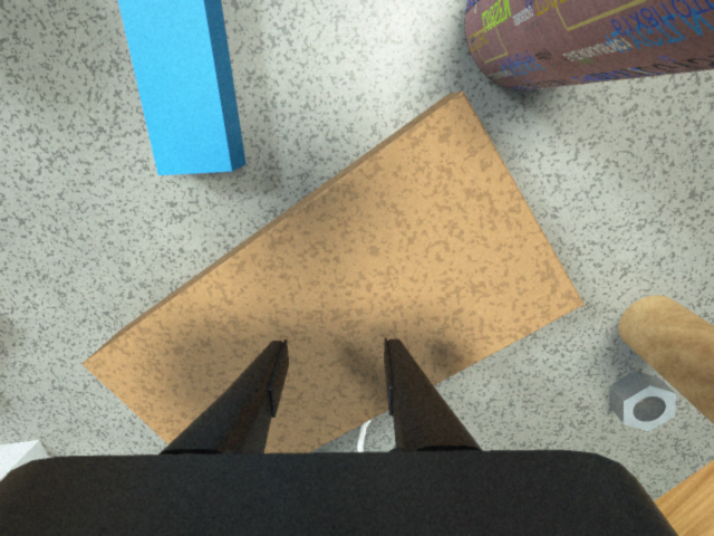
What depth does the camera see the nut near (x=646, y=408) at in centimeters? ~22.5 centimetres
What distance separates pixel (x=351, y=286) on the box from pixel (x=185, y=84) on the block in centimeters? ~10.2 centimetres
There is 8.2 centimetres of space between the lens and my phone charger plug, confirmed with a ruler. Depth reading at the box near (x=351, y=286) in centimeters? ~17.5 centimetres
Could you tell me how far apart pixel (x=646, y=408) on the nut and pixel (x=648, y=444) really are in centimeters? ~3.3 centimetres
